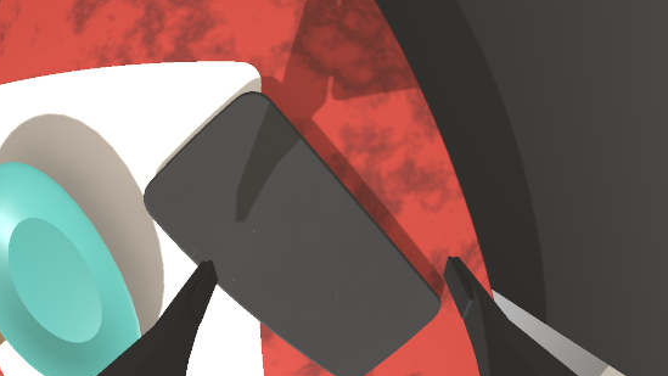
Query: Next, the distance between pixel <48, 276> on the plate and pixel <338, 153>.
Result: Somewhere around 0.187 metres.
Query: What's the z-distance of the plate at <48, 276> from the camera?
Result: 0.108 metres from the camera.
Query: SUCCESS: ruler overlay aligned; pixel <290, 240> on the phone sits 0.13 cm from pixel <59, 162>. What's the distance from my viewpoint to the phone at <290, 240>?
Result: That's 0.131 metres.
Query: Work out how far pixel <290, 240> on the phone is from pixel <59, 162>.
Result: That 0.13 cm doesn't fit this picture. I'd estimate 0.134 metres.
